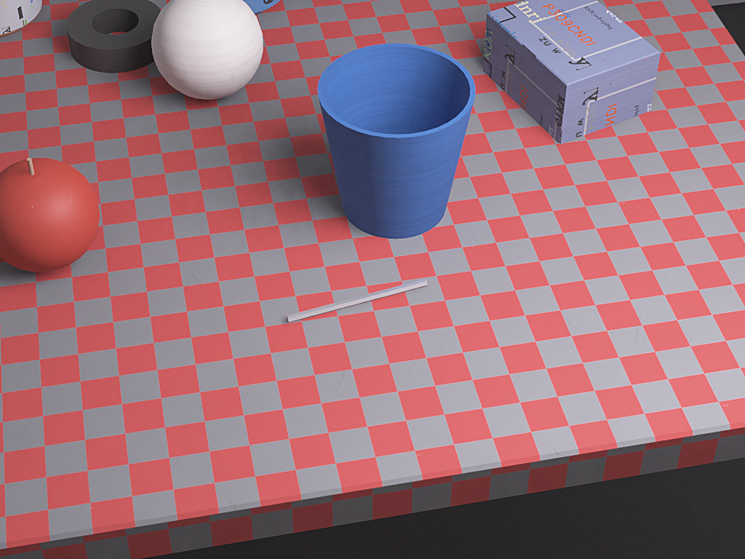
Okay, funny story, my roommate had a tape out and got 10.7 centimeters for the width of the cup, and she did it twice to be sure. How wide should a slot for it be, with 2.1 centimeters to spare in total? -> 12.8 centimeters
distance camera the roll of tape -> 127.5 centimeters
